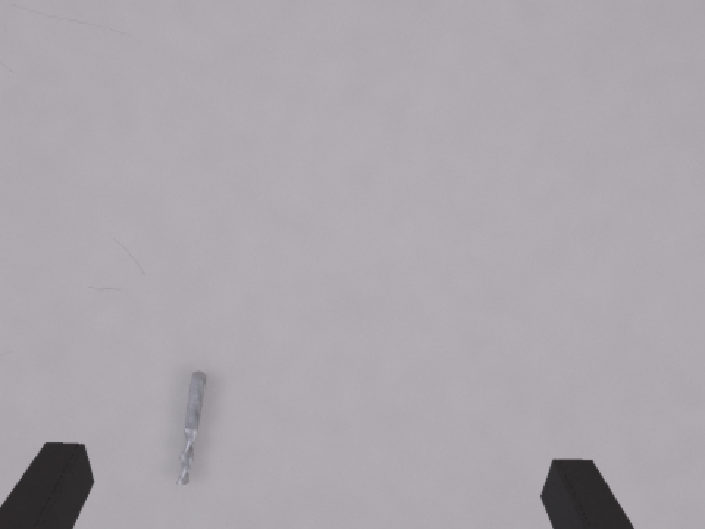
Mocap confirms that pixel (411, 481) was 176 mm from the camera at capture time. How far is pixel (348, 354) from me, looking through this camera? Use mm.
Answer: 164 mm from the camera.
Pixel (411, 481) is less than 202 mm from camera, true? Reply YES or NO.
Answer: YES
